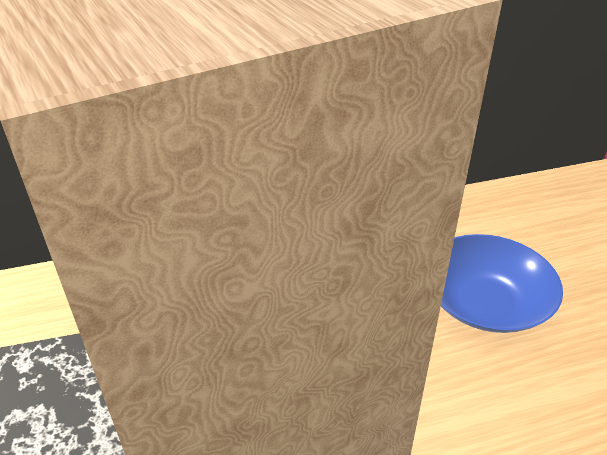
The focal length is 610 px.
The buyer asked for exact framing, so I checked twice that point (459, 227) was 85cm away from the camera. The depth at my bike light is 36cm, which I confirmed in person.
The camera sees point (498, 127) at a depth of 110cm.
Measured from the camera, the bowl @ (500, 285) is 76cm away.
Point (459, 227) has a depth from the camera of 85cm.
